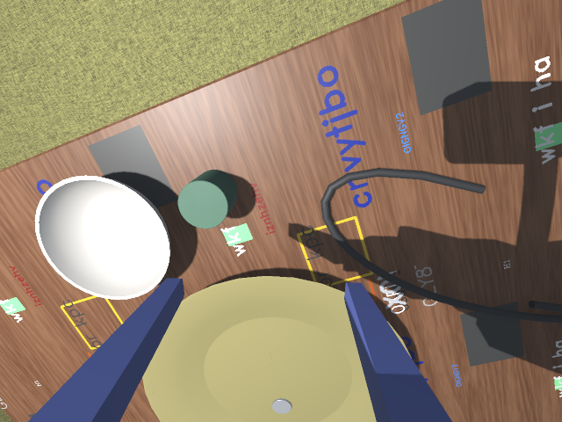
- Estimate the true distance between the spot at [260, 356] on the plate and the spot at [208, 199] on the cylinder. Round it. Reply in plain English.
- As the crow flies, the spot at [260, 356] on the plate to the spot at [208, 199] on the cylinder is 18 centimeters.
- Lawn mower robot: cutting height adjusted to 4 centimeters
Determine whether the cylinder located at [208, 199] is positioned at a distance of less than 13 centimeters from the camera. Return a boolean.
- false
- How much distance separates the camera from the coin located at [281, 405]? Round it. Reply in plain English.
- The z-distance from the camera to the coin located at [281, 405] is 31 centimeters.
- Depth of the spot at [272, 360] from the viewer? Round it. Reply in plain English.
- The spot at [272, 360] has a depth from the camera of 29 centimeters.
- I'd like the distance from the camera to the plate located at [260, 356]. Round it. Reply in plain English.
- The range from the camera to the plate located at [260, 356] is 29 centimeters.
